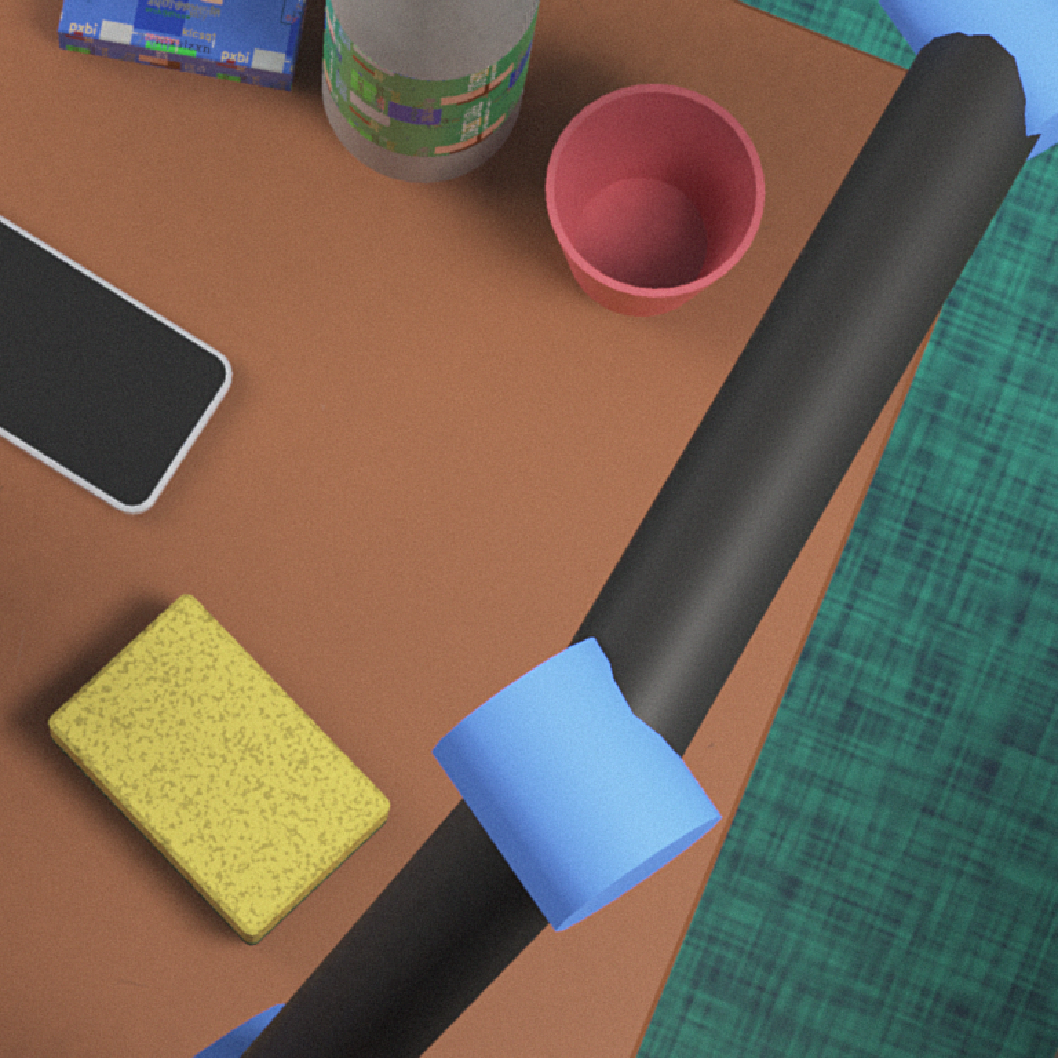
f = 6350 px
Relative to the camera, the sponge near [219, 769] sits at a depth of 232 centimetres.
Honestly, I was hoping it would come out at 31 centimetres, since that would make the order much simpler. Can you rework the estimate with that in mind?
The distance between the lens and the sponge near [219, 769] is 232 centimetres.
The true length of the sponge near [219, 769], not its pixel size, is 11 centimetres.
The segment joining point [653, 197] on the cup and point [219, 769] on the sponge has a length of 28 centimetres.
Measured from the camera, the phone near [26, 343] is 237 centimetres away.
